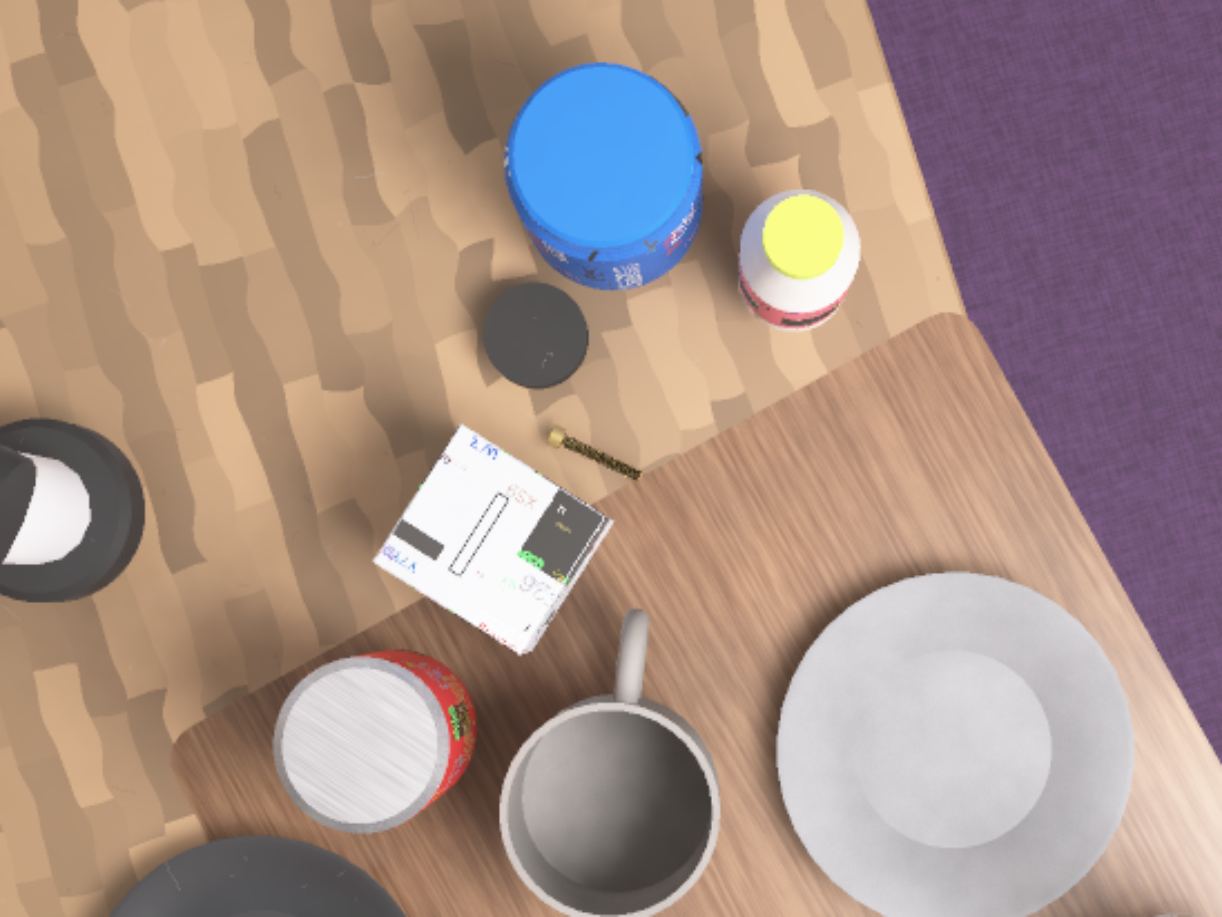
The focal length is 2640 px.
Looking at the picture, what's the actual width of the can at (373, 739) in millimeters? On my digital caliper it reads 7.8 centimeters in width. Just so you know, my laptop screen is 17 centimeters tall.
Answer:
78 millimeters
